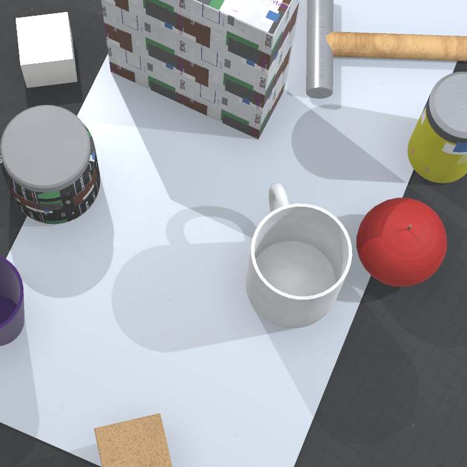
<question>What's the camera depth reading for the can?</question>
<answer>110.1 centimeters.</answer>
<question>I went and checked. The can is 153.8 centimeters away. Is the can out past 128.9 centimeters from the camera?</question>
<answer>Yes.</answer>
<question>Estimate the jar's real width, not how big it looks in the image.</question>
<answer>12.2 centimeters.</answer>
